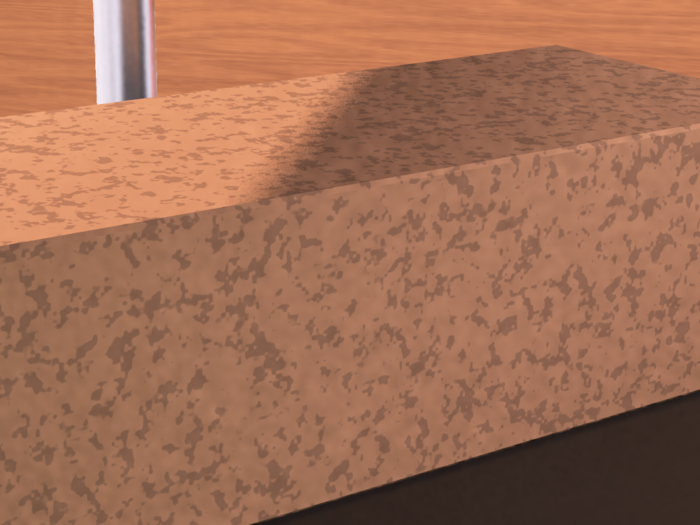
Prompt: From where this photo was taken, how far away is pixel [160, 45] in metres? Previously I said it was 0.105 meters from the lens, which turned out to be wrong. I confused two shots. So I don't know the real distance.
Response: 3.544 meters.

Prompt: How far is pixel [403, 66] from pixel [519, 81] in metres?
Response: 0.028 meters.

